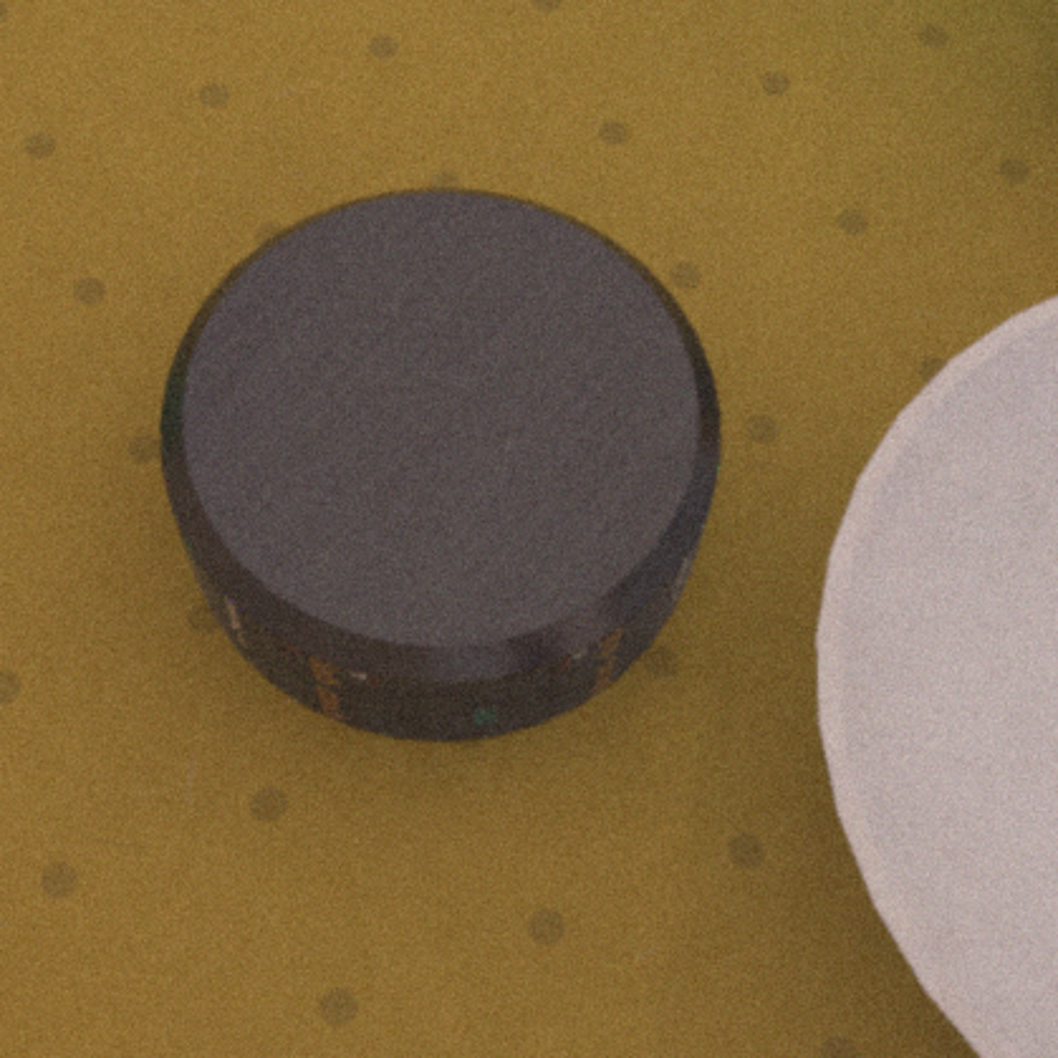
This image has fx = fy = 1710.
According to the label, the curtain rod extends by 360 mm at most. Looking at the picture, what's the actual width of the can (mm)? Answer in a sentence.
It's about 83 mm across.

